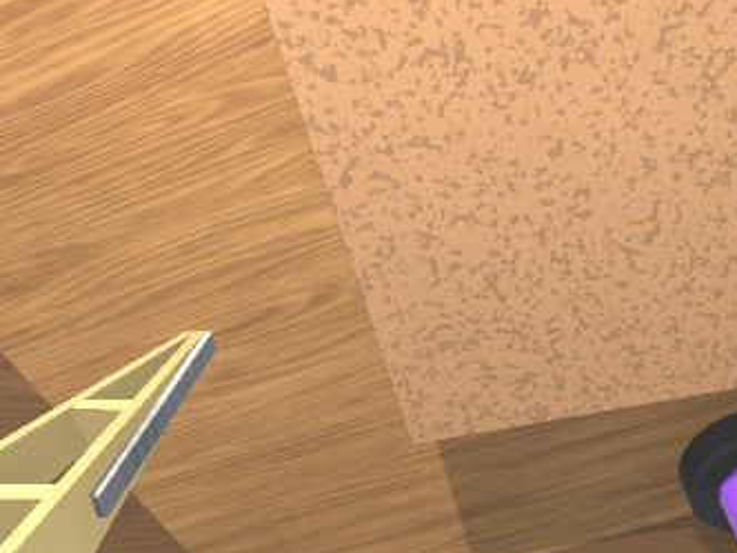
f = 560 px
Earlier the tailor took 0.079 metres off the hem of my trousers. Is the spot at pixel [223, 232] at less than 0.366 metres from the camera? Yes.
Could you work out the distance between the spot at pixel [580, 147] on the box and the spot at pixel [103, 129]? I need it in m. 0.213
